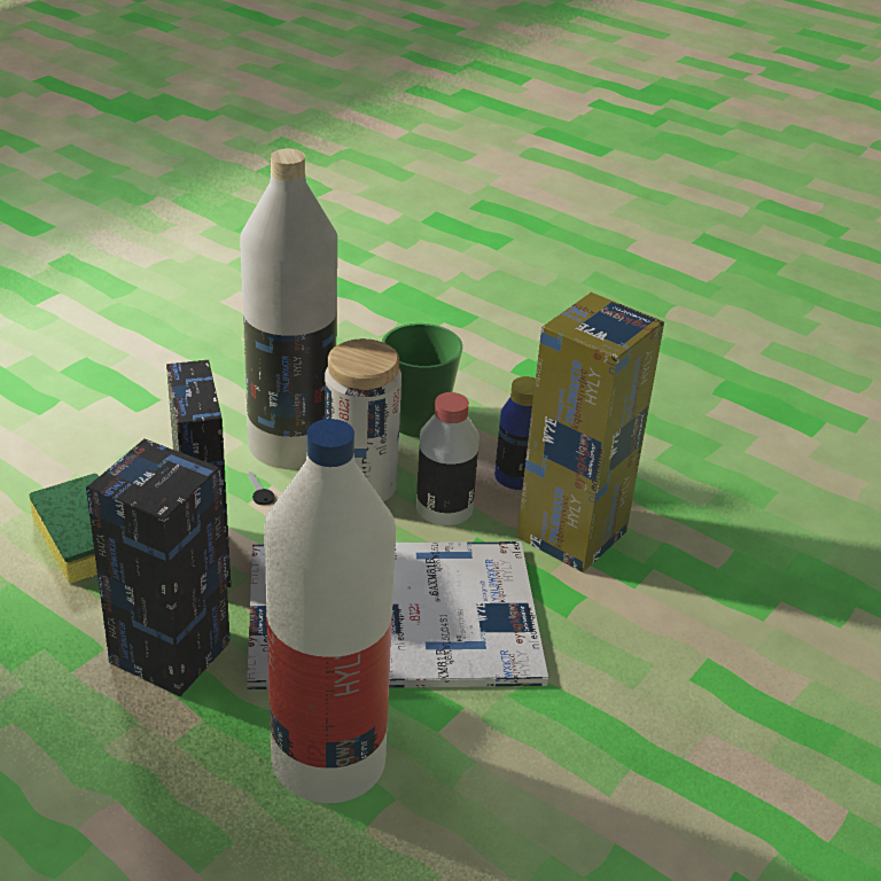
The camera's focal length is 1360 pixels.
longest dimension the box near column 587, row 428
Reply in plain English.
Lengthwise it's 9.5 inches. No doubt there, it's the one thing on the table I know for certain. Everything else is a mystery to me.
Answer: 9.5 inches end to end.
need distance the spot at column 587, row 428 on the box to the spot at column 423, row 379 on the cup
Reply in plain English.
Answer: I get 9.1 inches.
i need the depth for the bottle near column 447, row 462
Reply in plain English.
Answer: Depth: 48 inches.
